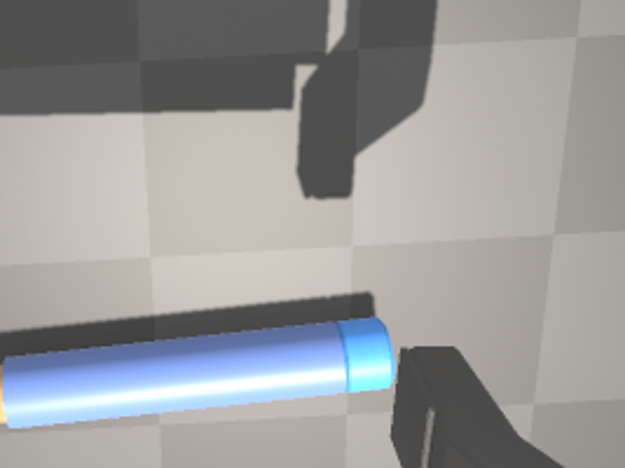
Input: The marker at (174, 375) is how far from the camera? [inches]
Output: around 8 in
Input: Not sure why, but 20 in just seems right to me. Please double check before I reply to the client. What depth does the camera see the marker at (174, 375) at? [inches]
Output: around 8 in
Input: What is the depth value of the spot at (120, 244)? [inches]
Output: around 8 in
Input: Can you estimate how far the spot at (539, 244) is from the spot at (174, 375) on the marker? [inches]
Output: around 3.6 in
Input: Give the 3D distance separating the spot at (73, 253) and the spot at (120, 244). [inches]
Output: around 0.4 in
